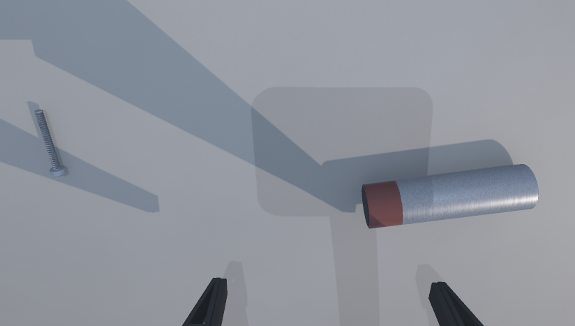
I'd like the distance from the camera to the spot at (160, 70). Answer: Around 152 mm.
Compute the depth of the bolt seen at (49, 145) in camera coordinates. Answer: That's 162 mm.
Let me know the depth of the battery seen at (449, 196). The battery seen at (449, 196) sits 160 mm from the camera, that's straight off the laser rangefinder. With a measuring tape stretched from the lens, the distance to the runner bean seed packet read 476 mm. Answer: It's 160 mm away.
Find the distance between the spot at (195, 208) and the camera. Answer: The camera is 182 mm from the spot at (195, 208).
